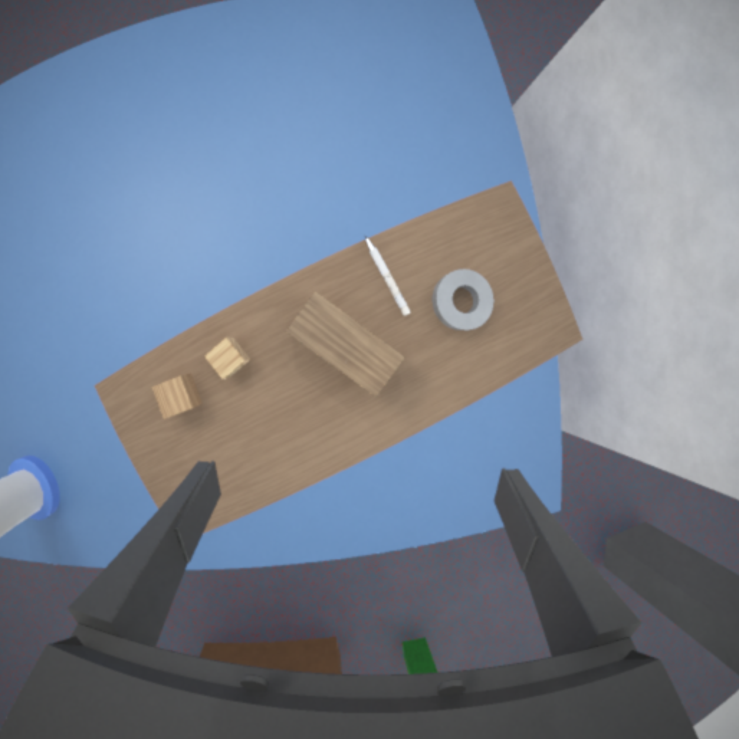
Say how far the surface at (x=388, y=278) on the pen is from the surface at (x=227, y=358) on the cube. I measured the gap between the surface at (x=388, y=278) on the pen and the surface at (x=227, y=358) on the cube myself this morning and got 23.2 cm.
23.2 cm
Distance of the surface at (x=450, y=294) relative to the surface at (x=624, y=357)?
roughly 52.7 cm
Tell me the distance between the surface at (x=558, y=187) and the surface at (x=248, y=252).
roughly 82.4 cm
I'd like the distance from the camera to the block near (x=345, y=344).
roughly 45.4 cm
